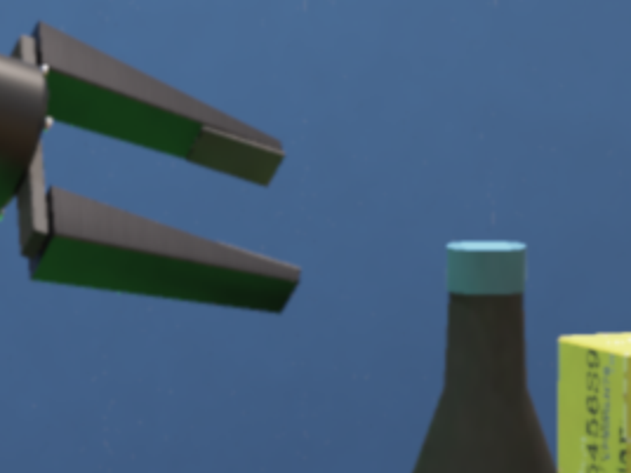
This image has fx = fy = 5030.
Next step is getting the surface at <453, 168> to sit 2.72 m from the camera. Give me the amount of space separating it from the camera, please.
5.96 m

